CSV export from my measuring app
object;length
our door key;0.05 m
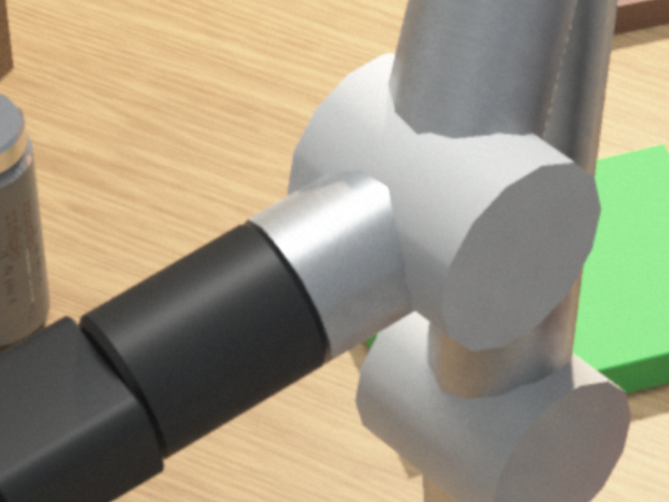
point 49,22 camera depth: 2 m
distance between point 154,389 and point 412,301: 0.11 m
